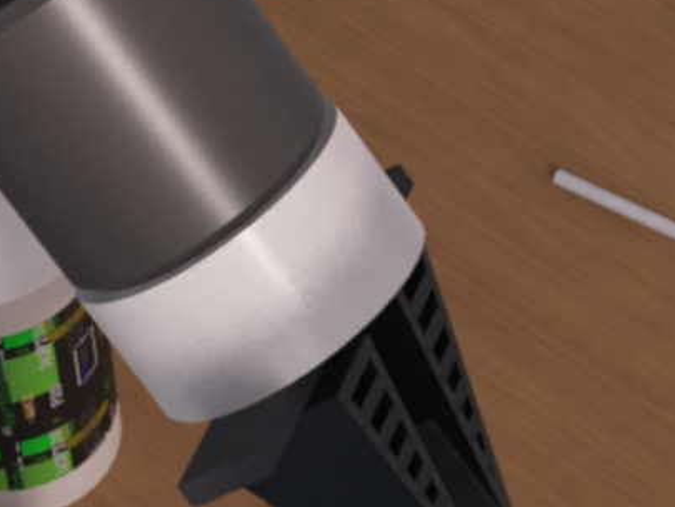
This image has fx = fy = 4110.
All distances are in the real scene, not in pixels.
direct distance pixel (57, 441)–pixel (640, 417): 18 cm
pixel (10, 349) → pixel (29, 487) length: 6.7 cm
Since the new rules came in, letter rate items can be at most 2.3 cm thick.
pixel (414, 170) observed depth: 132.2 cm
